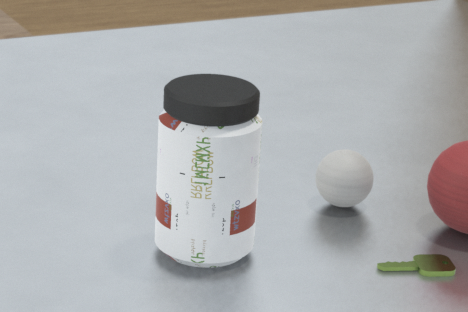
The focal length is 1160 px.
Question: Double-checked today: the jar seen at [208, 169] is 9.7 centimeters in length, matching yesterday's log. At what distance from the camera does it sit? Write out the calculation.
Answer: Real span = 9.7 cm, as given
Edges: (205, 267), (212, 73)
Span in the image = √((212 − 205)² + (267 − 73)²) = 194 px
Depth = focal length × real span / span in the image = 1160 × 9.7 / 194 = 58.0 cm
